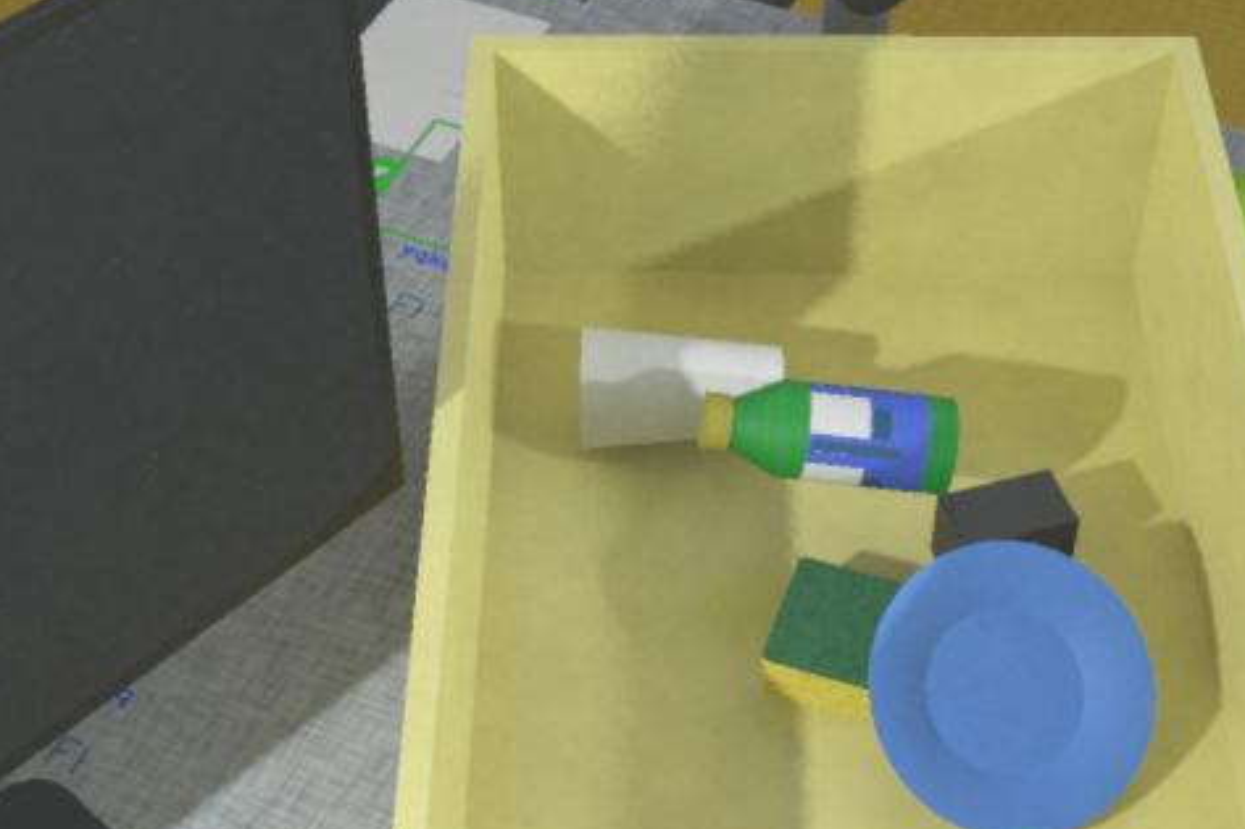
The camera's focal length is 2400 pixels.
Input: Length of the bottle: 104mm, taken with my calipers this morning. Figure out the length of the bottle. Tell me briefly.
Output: 104mm.
